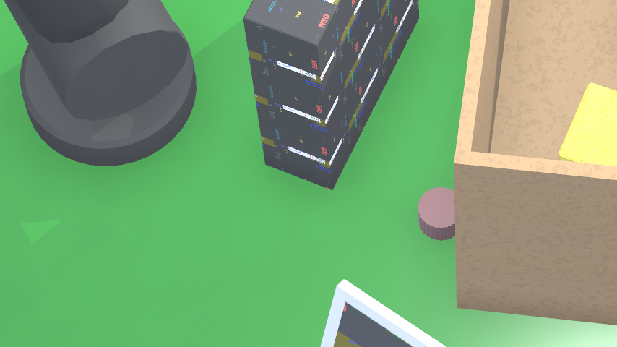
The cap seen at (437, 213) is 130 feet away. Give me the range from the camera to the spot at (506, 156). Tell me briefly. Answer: Maybe 5.6 feet.
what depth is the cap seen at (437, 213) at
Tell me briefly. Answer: About 6.3 feet, going by the photo. Is 130 feet a typo?
